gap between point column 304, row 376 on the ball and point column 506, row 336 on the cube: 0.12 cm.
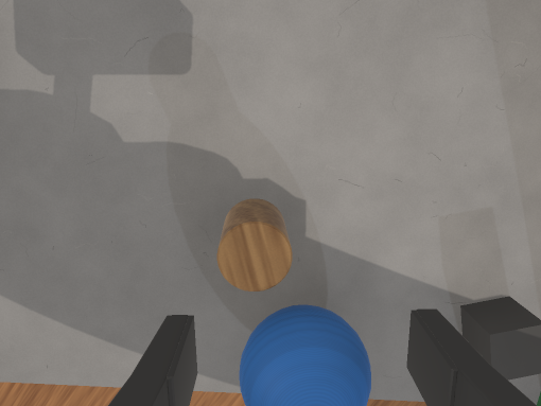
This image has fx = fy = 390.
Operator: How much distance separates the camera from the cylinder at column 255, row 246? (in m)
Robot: 0.174 m.
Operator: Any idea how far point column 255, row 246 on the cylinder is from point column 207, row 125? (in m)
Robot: 0.07 m.
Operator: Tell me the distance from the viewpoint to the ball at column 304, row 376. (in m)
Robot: 0.172 m.
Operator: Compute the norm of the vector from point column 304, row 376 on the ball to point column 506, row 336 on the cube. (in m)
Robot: I think there's been a mix-up: it looks like 0.115 m, not 0.12 cm.
